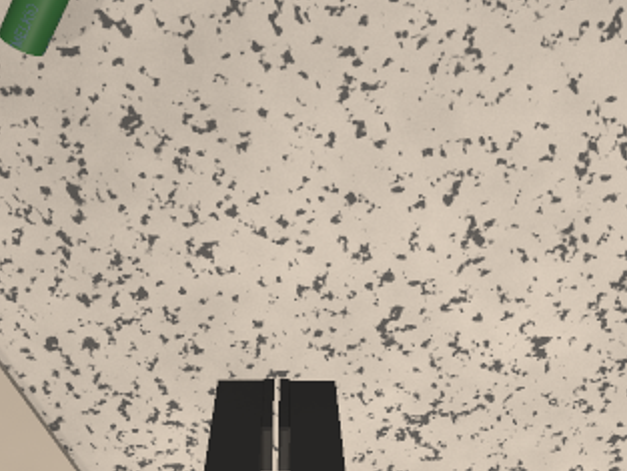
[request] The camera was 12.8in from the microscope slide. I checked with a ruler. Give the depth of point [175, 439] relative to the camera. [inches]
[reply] 10.5
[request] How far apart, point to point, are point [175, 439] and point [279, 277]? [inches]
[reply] 3.6
